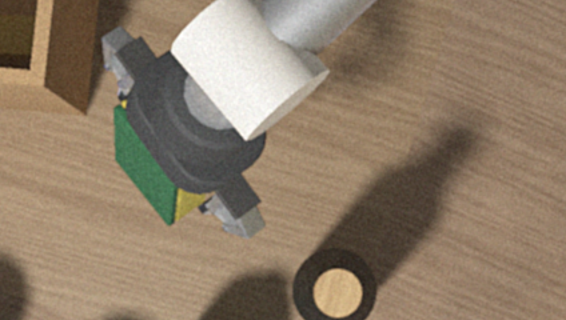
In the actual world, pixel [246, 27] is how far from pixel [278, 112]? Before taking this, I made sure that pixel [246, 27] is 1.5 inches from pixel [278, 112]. From what you told me, 1.5 inches.
